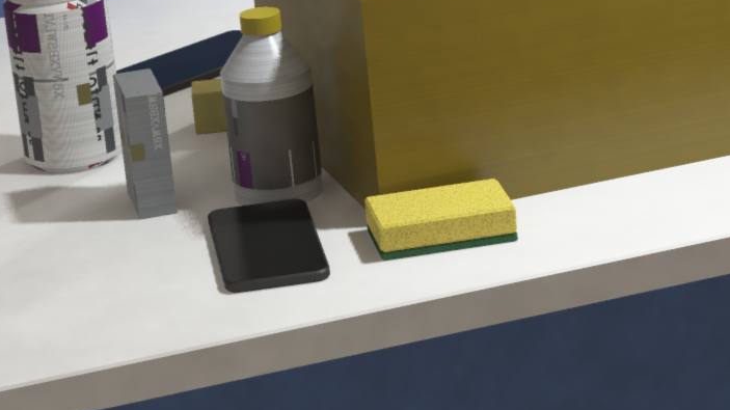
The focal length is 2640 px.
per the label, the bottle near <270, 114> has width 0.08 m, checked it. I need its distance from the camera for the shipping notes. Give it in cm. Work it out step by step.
Actual size = 8.0 cm, as given
Endpoints: (224, 110), (314, 101)
Size in pixels = sqrt((314 - 224)**2 + (110 - 101)**2) = 90 px
Distance = focal length * actual size / size in pixels = 2640 * 8.0 / 90 = 234.7 cm
